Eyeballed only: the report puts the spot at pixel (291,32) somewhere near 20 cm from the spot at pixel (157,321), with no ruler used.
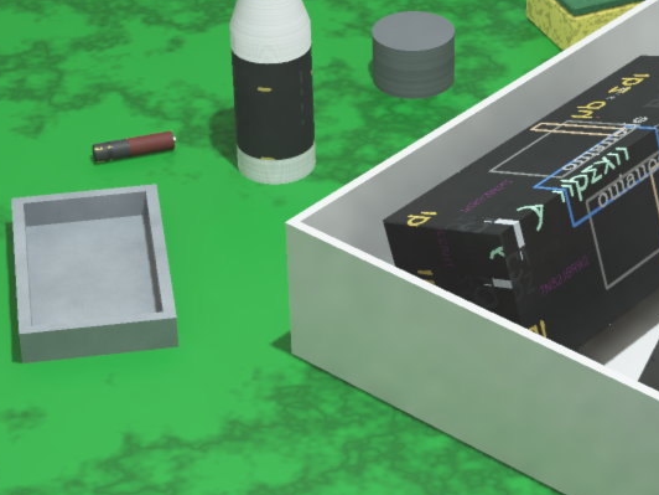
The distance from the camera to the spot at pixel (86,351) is 116.1 cm.
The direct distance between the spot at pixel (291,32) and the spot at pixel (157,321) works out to 18.1 cm.
